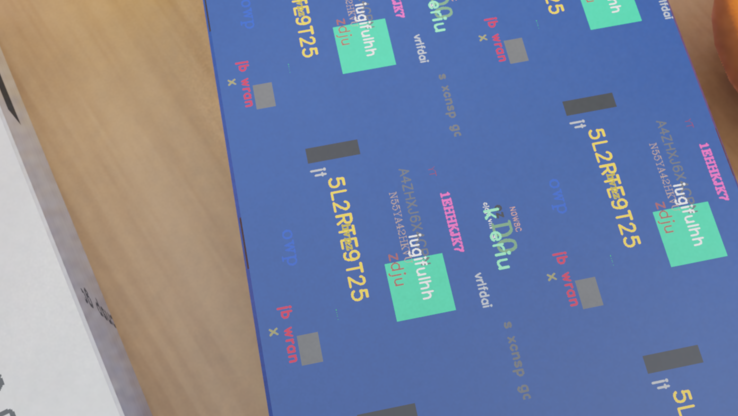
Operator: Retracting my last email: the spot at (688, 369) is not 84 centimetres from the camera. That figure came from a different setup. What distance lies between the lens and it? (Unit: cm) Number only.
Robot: 17
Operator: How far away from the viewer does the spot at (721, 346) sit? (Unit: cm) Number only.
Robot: 17
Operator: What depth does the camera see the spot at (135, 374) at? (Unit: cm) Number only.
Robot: 24
